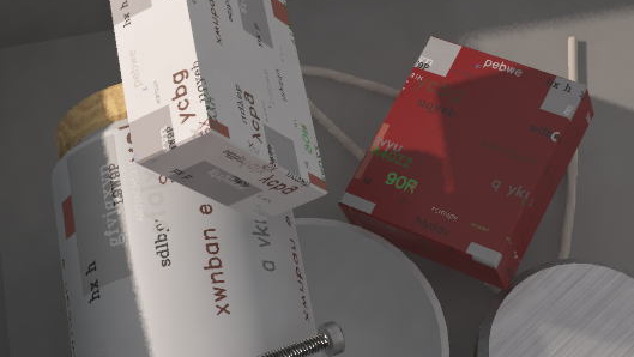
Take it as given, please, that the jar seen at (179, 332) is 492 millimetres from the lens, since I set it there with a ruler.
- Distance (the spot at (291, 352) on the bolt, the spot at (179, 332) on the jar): 39 millimetres
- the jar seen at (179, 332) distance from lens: 492 millimetres
